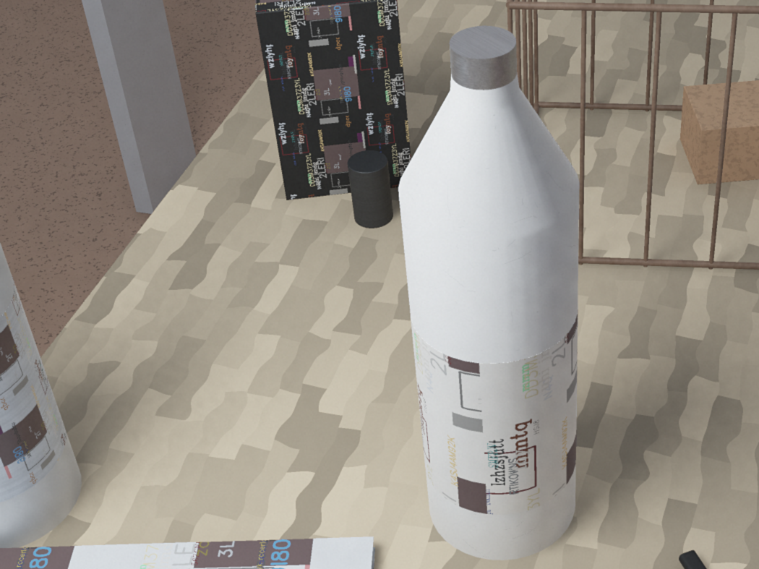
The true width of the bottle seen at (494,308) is 8.5 cm.
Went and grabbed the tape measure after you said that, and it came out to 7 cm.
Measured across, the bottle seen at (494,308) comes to 7 cm.
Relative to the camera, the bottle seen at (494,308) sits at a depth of 51.6 cm.
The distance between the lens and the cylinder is 80 cm.
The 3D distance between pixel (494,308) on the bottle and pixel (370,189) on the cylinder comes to 30.3 cm.
